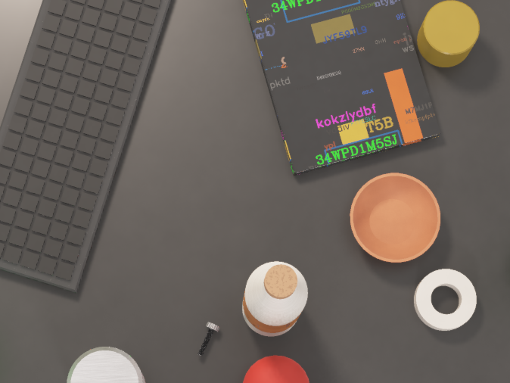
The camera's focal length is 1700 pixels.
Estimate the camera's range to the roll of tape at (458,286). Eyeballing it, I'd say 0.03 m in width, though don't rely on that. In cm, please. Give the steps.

True size ≈ 6.4 cm
Opposite edges: (417, 313), (472, 285)
Size in the image = √((472 - 417)² + (313 - 285)²) = 62 px
Depth = focal length · true size / size in the image = 1700 · 6.4 / 62 = 175.5 cm
